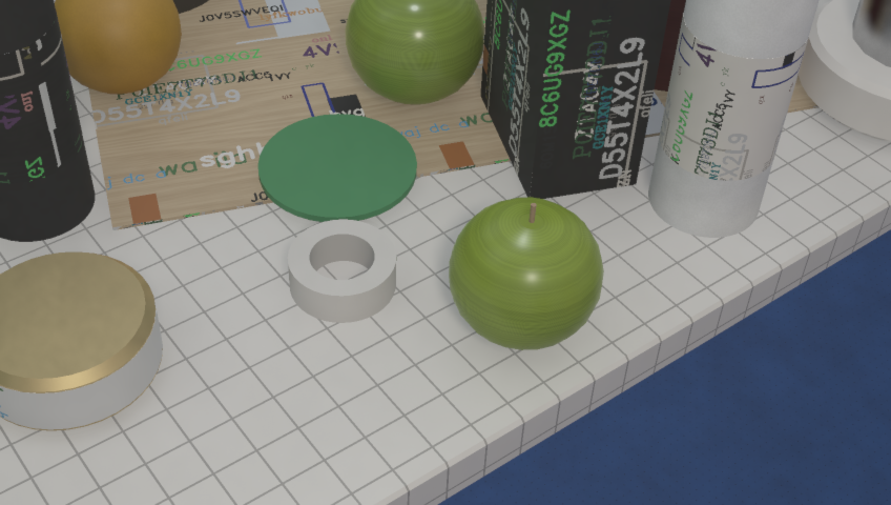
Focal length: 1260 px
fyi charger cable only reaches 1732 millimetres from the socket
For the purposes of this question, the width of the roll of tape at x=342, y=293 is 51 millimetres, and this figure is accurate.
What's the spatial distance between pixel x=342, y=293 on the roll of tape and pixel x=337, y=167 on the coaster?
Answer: 106 millimetres
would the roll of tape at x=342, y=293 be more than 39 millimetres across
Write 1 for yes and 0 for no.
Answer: 1
